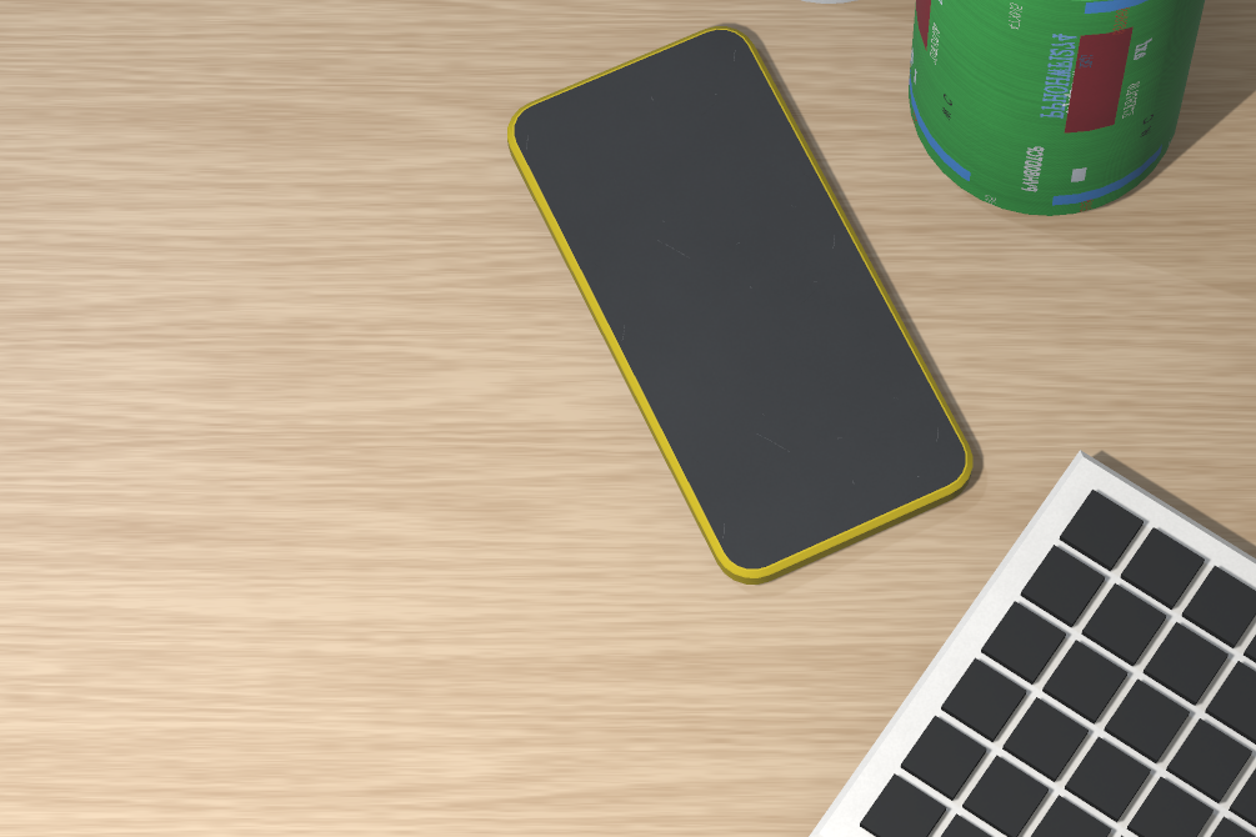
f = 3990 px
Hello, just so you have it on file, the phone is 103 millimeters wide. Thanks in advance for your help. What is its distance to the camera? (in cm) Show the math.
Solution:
Real size = 10.3 cm, as given
Opposite edges: (616, 364), (859, 241)
Apparent size = √((859 - 616)² + (364 - 241)²) = 272 px
Depth = focal length · real size / apparent size = 3990 · 10.3 / 272 = 151.1 cm
